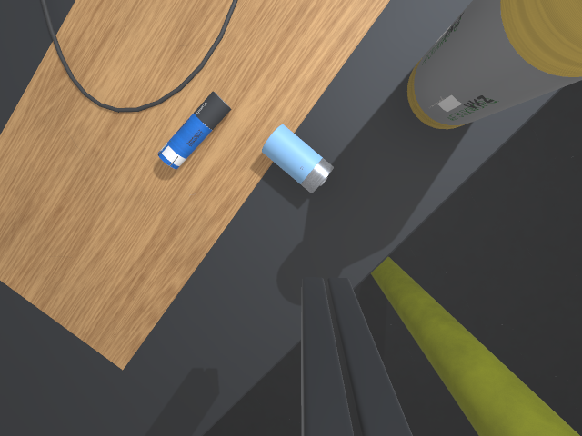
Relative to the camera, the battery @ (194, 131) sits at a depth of 21.8 cm.
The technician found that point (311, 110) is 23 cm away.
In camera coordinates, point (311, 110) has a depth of 23 cm.
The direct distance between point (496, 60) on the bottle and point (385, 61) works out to 11.1 cm.
